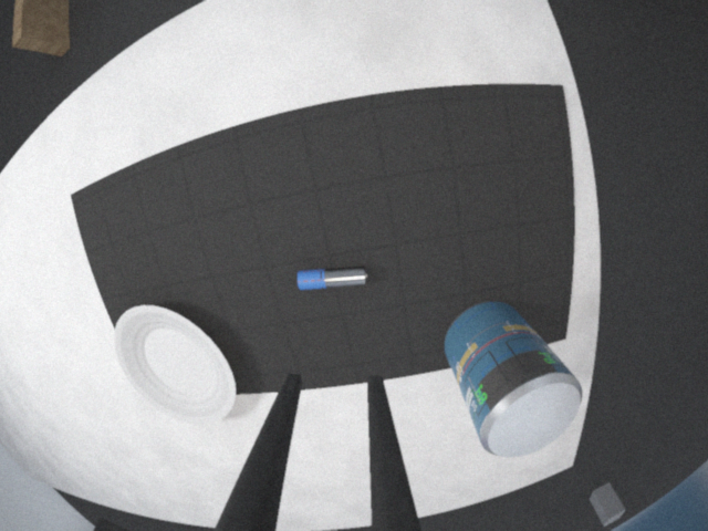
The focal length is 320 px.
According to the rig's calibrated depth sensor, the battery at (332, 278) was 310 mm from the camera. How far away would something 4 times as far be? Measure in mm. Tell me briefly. Going by the figure you gave, it's 1240 mm.
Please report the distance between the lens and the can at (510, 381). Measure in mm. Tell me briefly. That's 214 mm.
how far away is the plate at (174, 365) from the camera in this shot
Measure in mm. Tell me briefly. 369 mm.
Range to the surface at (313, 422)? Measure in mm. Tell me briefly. Depth: 403 mm.
